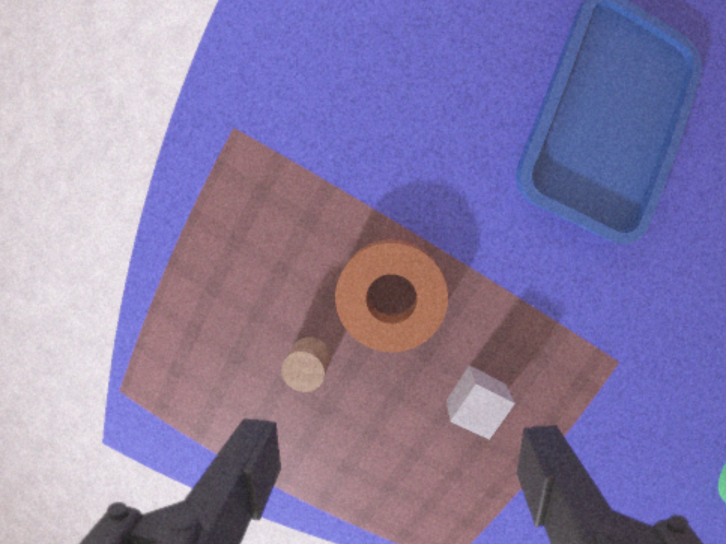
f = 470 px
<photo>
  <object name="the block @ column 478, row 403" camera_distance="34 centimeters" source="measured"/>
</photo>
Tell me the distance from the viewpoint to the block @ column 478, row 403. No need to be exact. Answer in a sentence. Relative to the camera, the block @ column 478, row 403 sits at a depth of 34 centimeters.
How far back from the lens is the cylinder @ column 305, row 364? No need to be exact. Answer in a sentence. The depth of the cylinder @ column 305, row 364 is 35 centimeters.
